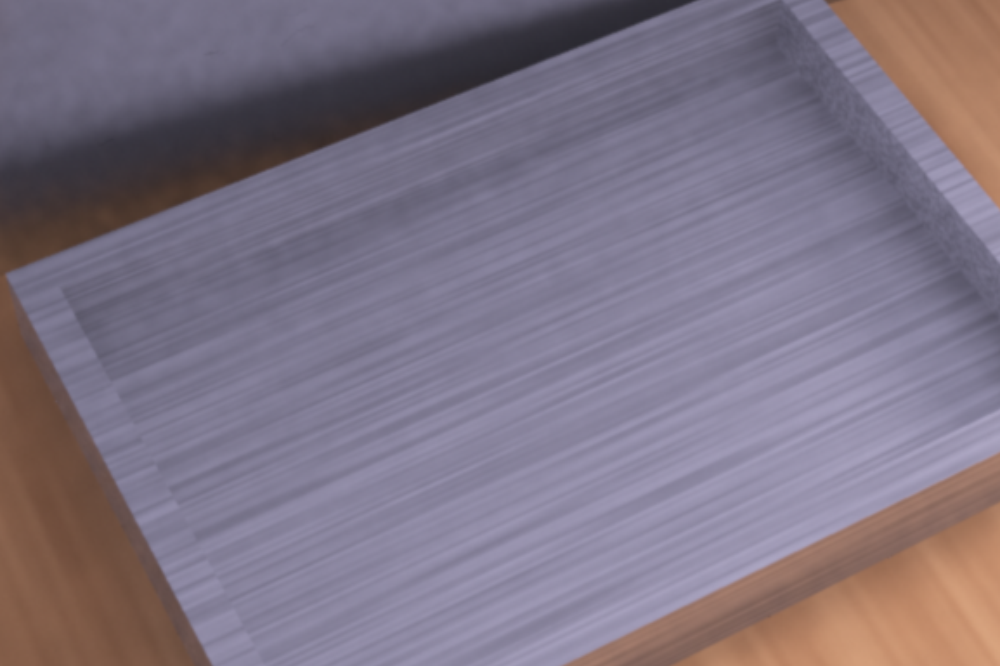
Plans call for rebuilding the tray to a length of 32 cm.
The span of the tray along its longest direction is 10.1 cm.
